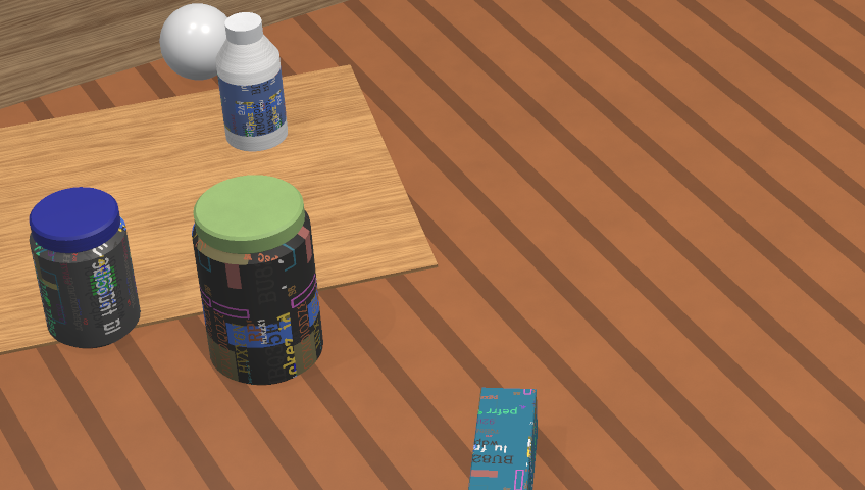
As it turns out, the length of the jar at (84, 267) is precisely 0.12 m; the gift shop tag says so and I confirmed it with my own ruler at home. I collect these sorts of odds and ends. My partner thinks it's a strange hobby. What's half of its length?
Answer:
That comes to 0.06 m.
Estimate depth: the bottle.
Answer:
The depth is 1.7 m.
